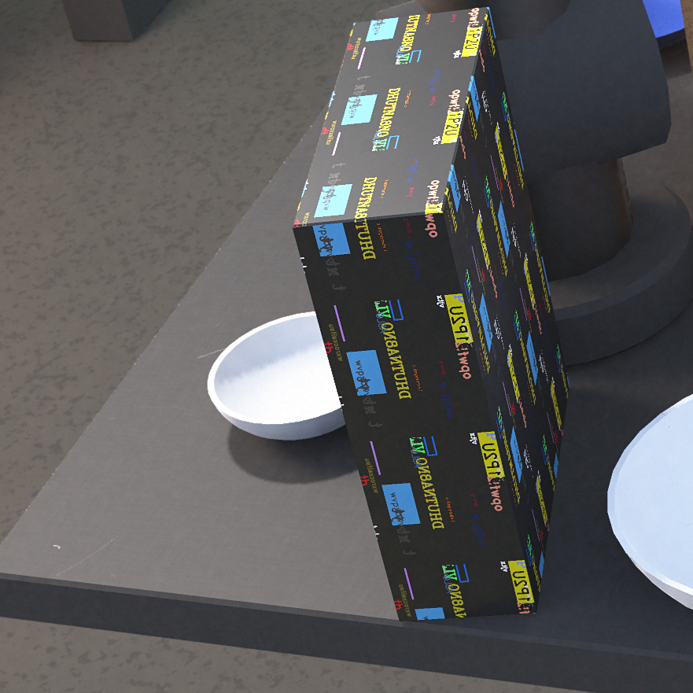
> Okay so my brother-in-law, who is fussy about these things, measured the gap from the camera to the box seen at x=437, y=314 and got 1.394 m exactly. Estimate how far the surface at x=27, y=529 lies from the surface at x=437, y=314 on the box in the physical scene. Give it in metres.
About 0.391 m.
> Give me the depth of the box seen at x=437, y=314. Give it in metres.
1.394 m.
